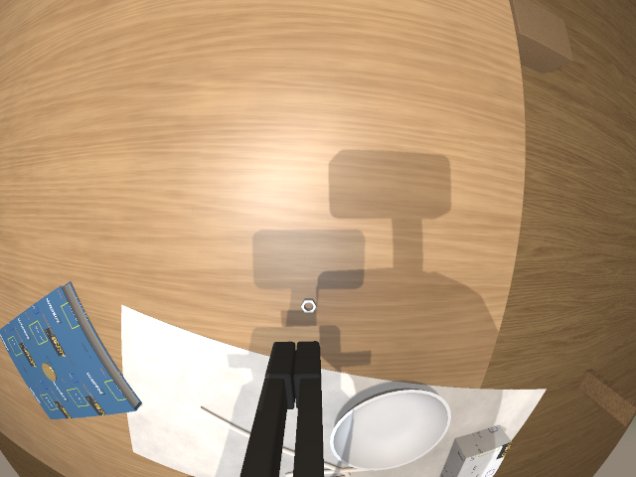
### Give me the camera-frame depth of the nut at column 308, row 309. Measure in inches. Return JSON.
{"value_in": 8.2}

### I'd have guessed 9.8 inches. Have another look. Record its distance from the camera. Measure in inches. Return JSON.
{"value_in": 8.2}

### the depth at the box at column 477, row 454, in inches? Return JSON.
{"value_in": 8.3}

